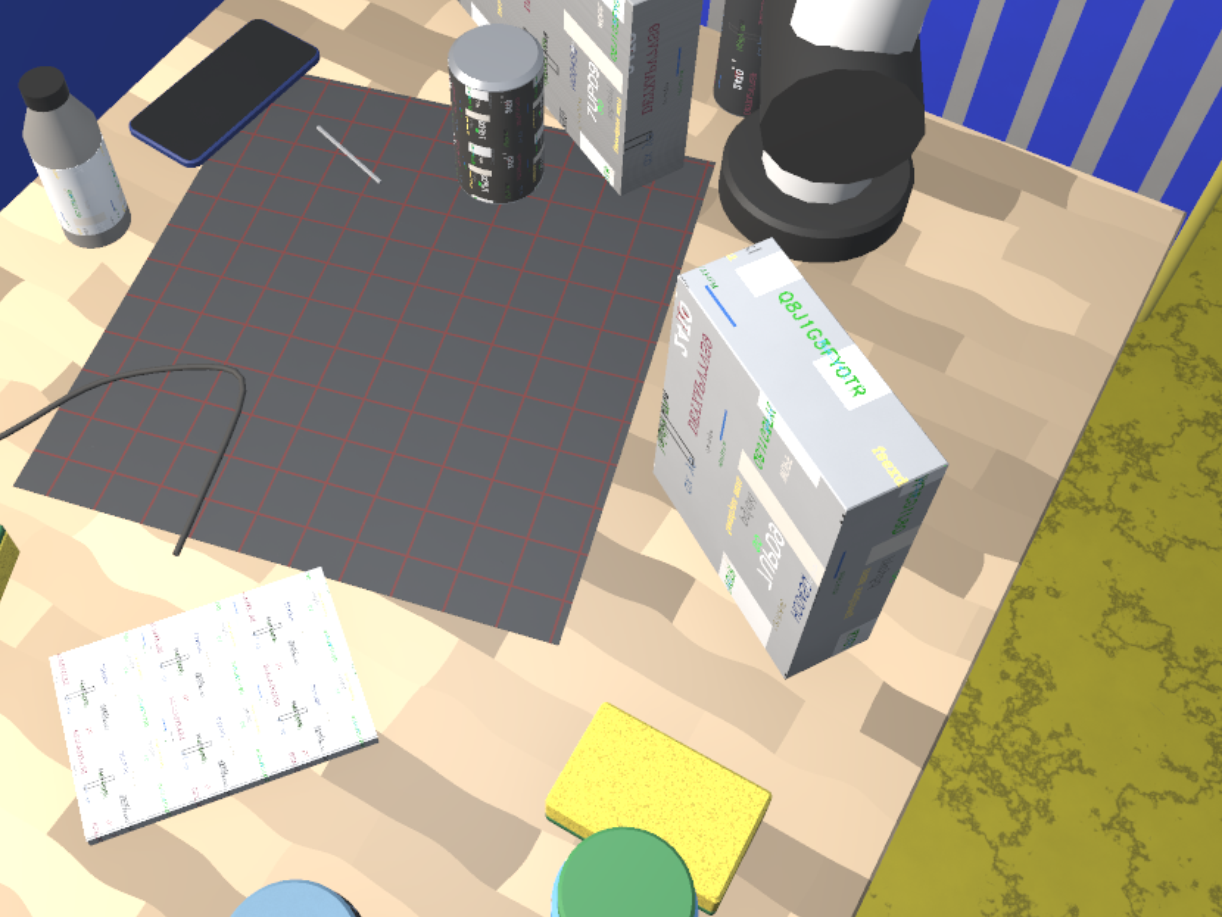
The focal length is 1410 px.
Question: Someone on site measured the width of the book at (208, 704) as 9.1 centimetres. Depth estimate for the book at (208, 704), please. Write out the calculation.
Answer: True size ≈ 9.1 cm (your figure)
Edges: (174, 615), (234, 794)
Apparent size = √((234 − 174)² + (794 − 615)²) = 189 px
Depth = focal length × true size ÷ apparent size = 1410 × 9.1 ÷ 189 = 67.9 cm
